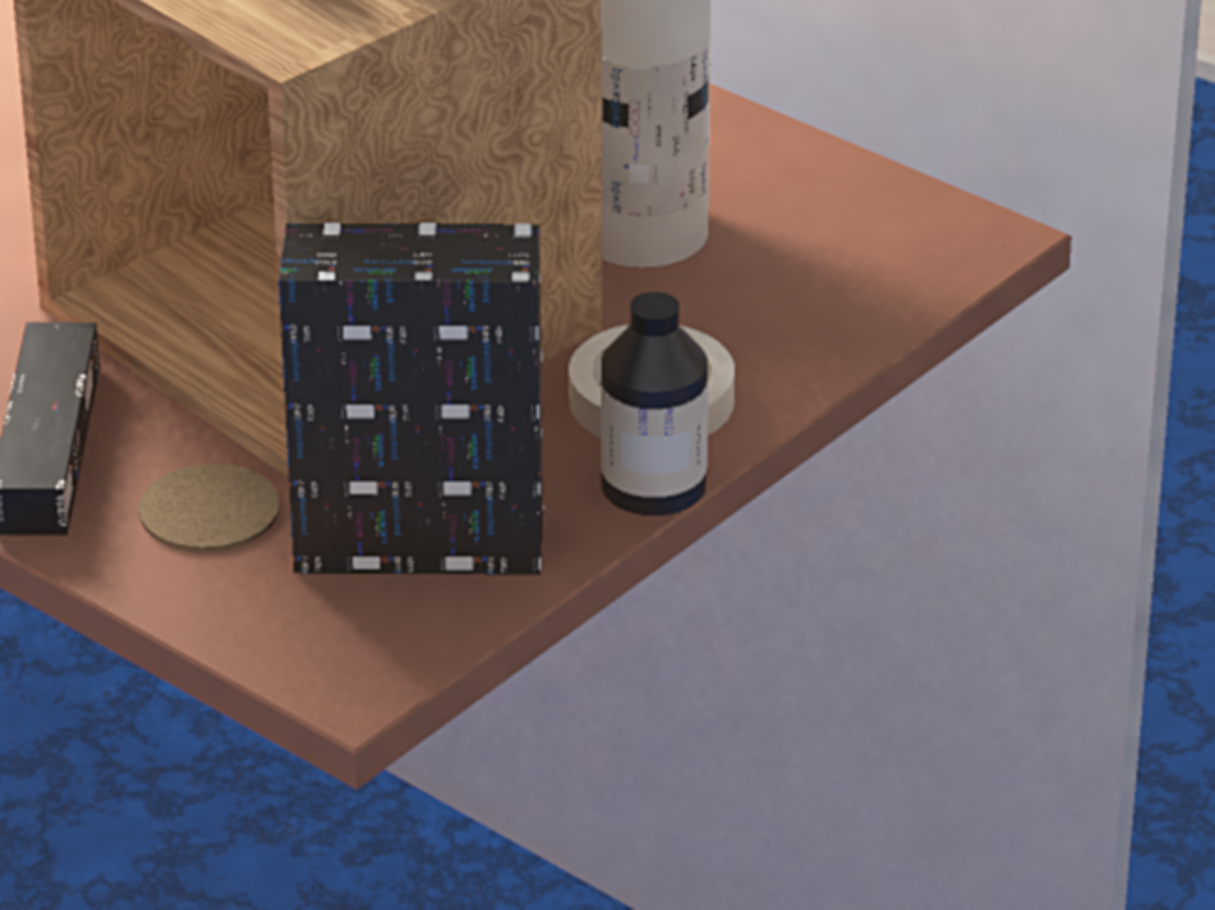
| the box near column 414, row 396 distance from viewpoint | 2.58 m |
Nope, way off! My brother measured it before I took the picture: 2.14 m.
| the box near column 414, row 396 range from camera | 2.14 m |
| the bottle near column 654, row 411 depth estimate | 2.2 m |
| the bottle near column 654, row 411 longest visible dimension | 0.12 m |
